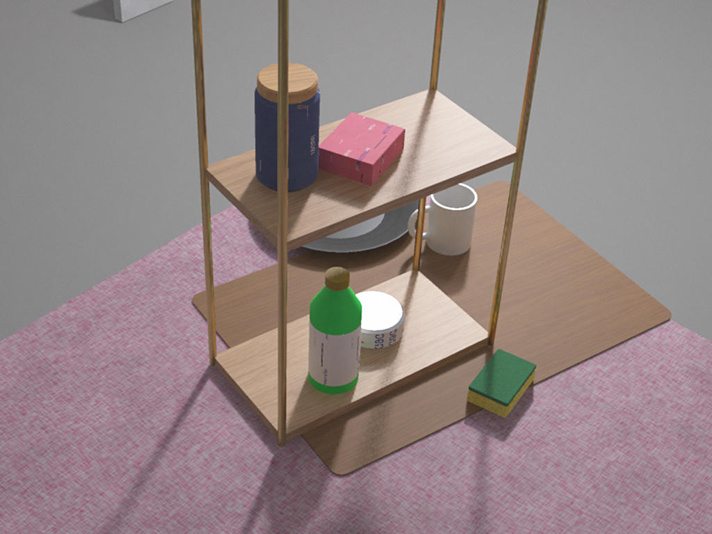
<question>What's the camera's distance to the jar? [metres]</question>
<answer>1.28 metres</answer>
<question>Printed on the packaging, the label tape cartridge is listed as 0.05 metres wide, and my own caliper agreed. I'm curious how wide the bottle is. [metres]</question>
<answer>0.06 metres</answer>
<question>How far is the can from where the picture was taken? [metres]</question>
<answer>1.58 metres</answer>
